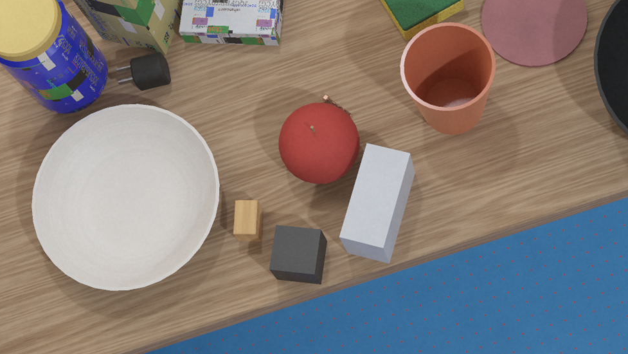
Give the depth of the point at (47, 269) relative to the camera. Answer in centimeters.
About 116.5 centimeters.
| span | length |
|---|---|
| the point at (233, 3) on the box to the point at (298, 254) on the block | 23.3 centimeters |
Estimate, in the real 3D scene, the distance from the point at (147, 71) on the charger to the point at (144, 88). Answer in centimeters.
About 2.2 centimeters.
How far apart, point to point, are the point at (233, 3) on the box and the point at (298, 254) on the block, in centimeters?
23.3 centimeters.
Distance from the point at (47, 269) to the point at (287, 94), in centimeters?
About 25 centimeters.
